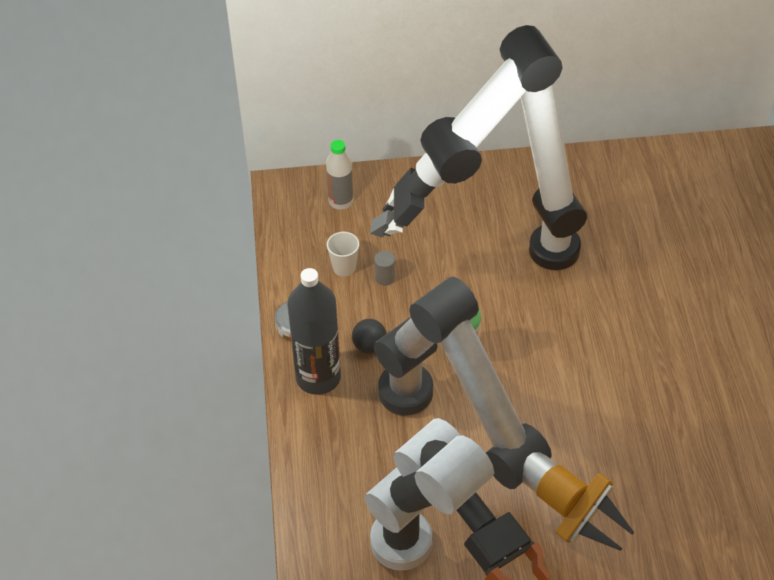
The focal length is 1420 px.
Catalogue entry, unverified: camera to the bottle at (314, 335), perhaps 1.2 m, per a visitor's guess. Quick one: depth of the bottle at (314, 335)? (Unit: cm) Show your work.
True span ≈ 8.7 cm
Edges: (290, 333), (337, 329)
Span in the image = √((337 - 290)² + (333 - 329)²) = 47 px
Depth = focal length × true span / span in the image = 1420 × 8.7 / 47 = 262.9 cm
